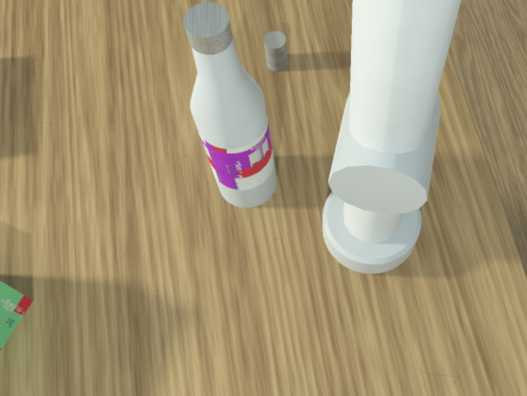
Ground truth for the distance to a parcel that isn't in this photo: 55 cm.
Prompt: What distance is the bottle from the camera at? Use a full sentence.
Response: The camera is separated from the bottle by 44.6 cm.

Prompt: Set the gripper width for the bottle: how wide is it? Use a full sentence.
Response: The bottle has a width of 5.7 cm.

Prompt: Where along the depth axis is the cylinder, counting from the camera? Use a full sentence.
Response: Along the camera's viewing axis, the cylinder is 62.2 cm out.

